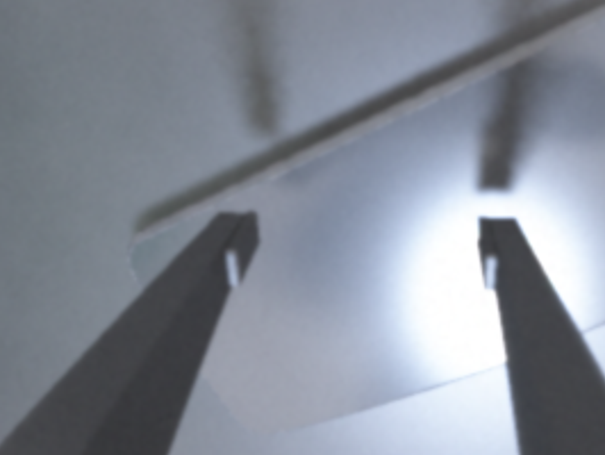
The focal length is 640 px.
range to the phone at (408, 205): 14 centimetres.
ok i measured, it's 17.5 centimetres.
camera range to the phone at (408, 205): 17.5 centimetres.
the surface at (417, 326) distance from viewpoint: 19.1 centimetres.
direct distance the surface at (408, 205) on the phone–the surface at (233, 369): 8.8 centimetres.
